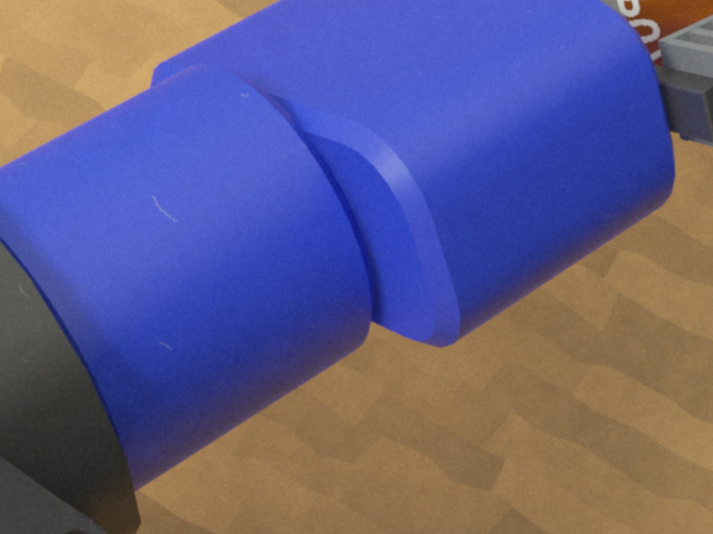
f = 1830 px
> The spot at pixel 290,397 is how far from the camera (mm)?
~533 millimetres
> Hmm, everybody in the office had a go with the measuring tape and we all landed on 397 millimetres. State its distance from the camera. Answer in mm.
397 millimetres
